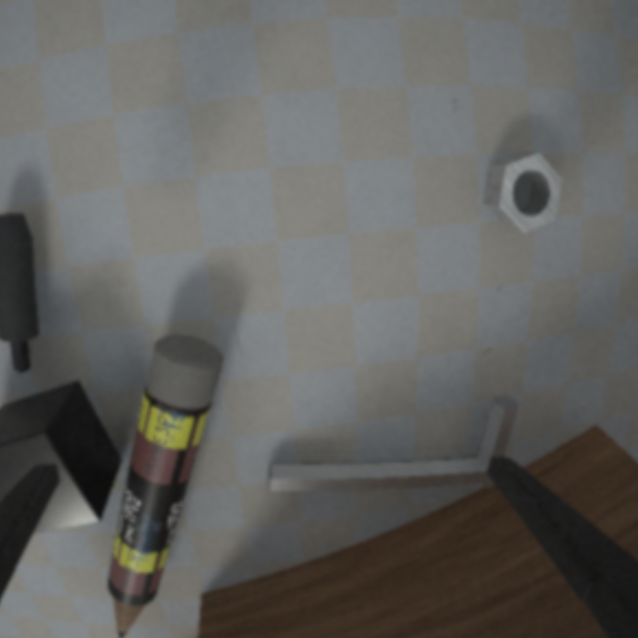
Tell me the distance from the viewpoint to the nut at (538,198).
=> Close to 131 mm.
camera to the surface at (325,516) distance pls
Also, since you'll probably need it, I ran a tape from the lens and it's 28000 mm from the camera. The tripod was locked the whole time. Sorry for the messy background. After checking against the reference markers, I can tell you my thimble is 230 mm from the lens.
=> That 28000 mm doesn't fit this picture. I'd estimate 162 mm.
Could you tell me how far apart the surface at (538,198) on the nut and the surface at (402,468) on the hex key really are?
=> About 91 mm, straight-line.
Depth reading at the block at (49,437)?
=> About 106 mm.
